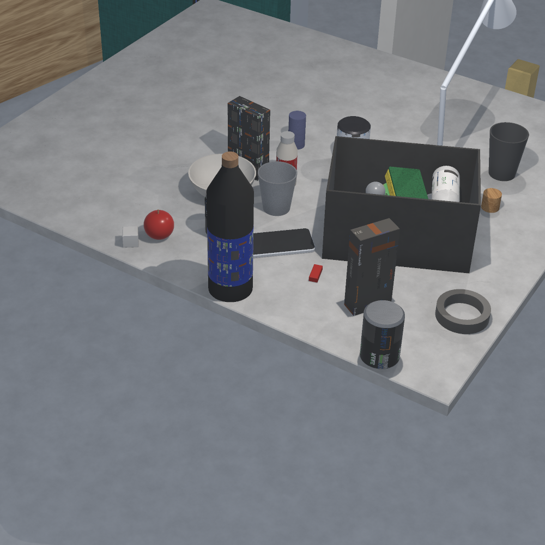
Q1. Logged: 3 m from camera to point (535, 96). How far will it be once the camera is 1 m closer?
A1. 2 m.

